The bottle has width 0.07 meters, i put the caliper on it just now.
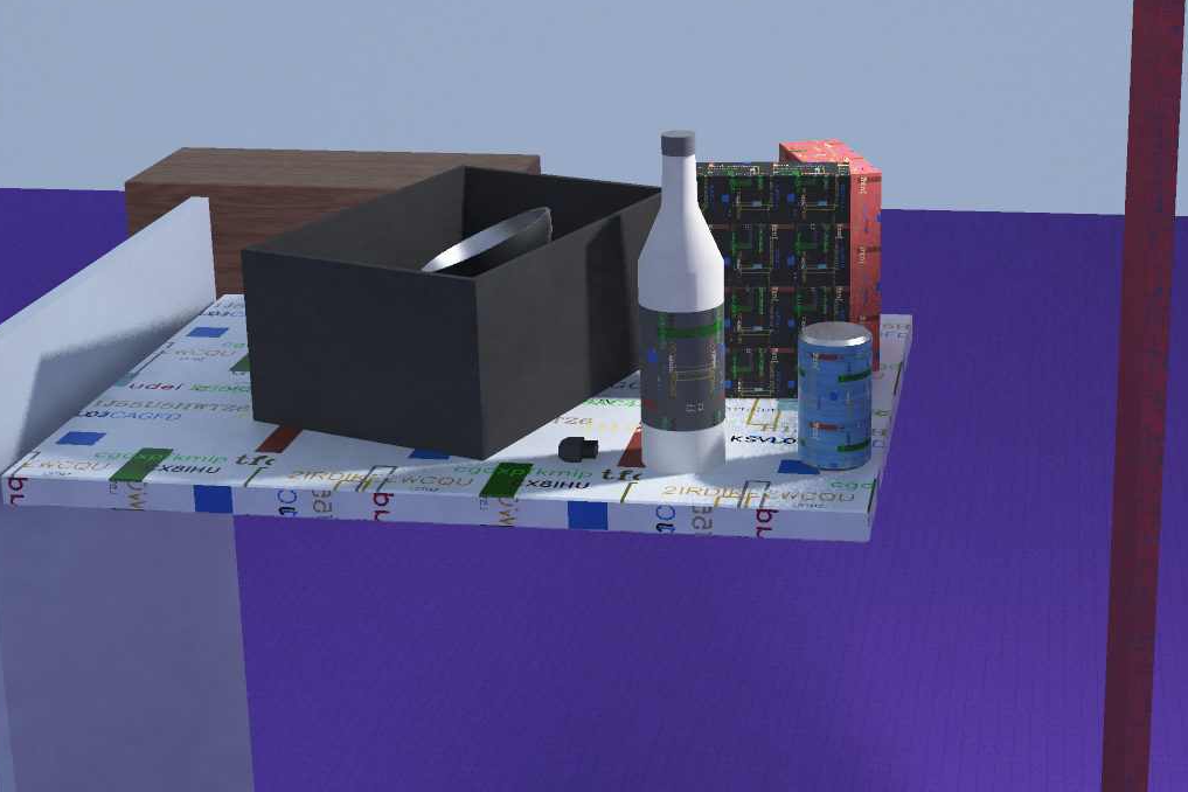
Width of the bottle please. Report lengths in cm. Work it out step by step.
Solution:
True span ≈ 7.0 cm (your figure)
There's nothing to calculate: the width is 7.0 cm.
